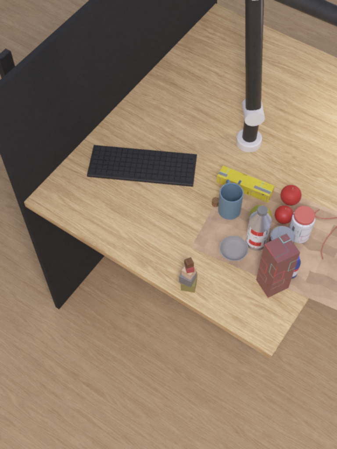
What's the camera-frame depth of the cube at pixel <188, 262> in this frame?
The camera sees the cube at pixel <188, 262> at a depth of 188cm.
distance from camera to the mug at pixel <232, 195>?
Relative to the camera, the mug at pixel <232, 195> sits at a depth of 214cm.
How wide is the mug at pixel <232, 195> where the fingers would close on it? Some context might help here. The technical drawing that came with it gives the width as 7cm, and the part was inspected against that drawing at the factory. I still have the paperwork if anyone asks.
The width across the mug at pixel <232, 195> works out to 7cm.
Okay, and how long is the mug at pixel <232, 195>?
The overall length of the mug at pixel <232, 195> works out to 12cm.
